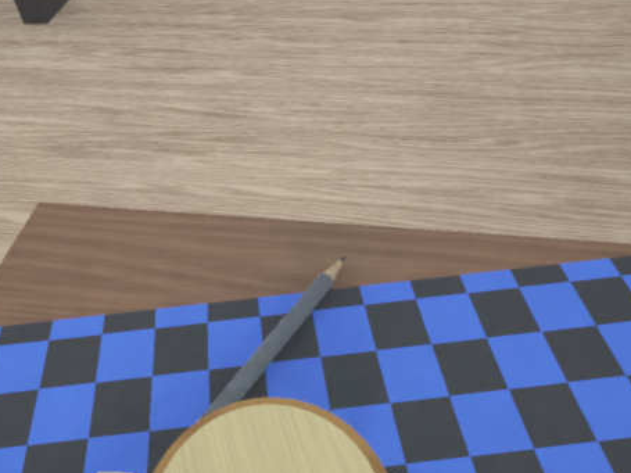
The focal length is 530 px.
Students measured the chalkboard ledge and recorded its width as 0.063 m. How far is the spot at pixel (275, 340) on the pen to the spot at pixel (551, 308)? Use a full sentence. The Euclidean distance from the spot at pixel (275, 340) on the pen to the spot at pixel (551, 308) measures 0.16 m.
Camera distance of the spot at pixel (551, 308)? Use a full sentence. The camera depth at the spot at pixel (551, 308) is 0.319 m.
